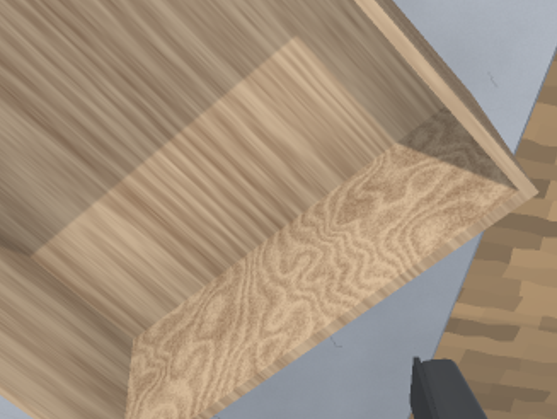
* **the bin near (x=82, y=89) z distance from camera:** 31 cm
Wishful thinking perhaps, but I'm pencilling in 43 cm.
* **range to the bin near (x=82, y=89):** 31 cm
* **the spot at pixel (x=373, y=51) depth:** 31 cm
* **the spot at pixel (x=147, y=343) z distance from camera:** 36 cm
